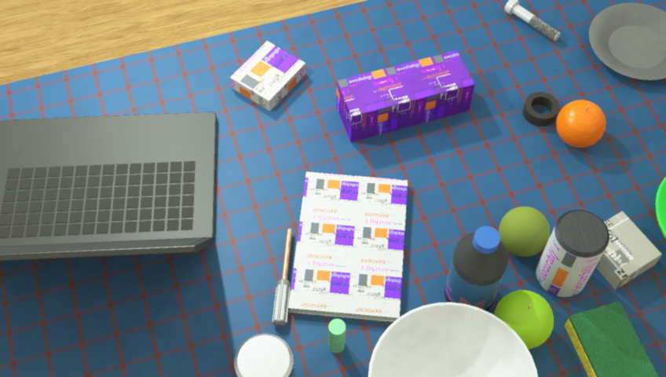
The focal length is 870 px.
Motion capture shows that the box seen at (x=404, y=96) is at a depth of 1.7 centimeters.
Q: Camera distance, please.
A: Roughly 124.1 centimeters. The 1.7 centimeters figure must have the wrong number or unit.
